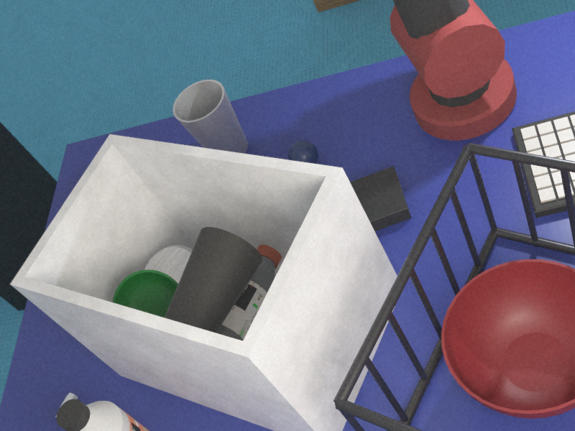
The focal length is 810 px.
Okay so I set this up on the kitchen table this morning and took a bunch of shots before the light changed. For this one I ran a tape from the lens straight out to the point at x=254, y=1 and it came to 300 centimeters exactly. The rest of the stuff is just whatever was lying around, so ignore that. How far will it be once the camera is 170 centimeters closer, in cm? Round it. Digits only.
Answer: 130
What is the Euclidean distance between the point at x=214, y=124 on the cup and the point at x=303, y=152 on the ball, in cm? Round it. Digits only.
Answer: 13
